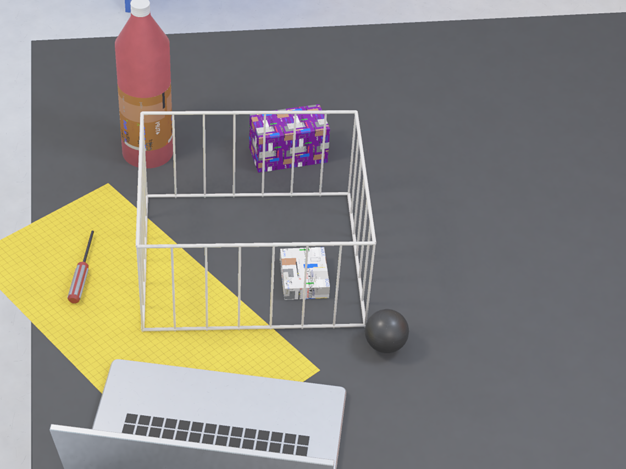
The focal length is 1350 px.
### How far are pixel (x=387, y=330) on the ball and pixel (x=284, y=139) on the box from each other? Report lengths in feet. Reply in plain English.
1.5ft or so.

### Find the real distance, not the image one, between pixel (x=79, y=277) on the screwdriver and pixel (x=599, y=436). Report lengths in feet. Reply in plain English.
My estimate is 2.7ft.

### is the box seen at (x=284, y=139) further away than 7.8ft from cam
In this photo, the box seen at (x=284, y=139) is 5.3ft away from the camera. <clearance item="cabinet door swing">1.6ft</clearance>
no

